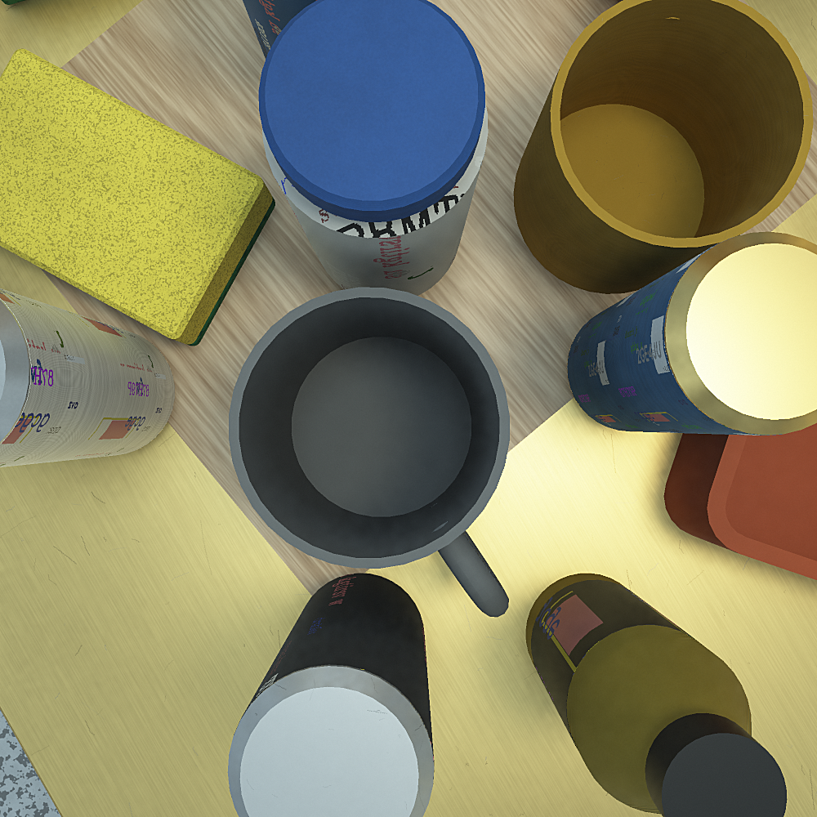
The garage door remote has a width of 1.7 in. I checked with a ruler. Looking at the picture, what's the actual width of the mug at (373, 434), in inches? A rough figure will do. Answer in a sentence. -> That'd be about 3 in.
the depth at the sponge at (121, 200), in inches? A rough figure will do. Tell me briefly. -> About 12 in.
